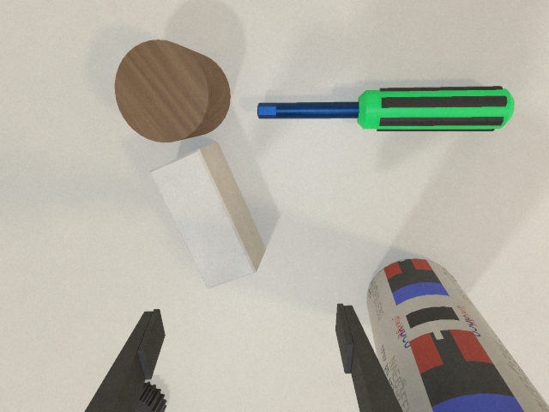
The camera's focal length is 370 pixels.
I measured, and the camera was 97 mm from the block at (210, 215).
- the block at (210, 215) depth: 97 mm
